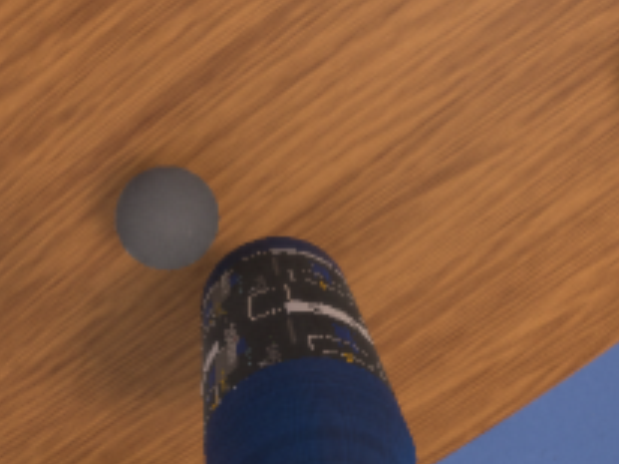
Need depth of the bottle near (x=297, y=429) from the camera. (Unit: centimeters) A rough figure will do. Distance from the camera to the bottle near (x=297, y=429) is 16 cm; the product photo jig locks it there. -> 16 cm.
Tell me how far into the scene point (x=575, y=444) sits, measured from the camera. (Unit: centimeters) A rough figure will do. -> 30 cm.
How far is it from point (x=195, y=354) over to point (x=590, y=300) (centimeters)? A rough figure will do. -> 15 cm.
